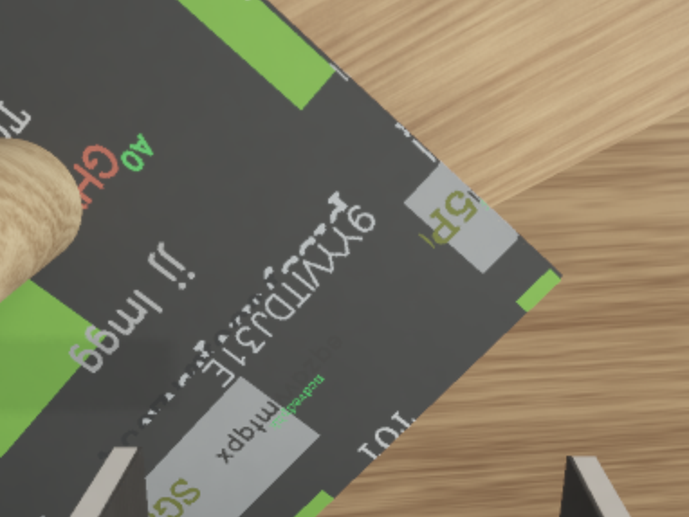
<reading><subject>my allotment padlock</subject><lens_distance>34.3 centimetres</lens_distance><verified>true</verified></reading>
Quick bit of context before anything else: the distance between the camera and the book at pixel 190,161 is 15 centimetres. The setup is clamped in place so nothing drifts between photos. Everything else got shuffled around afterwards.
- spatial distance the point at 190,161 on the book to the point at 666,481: 16.4 centimetres.
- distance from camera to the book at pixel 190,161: 15 centimetres.
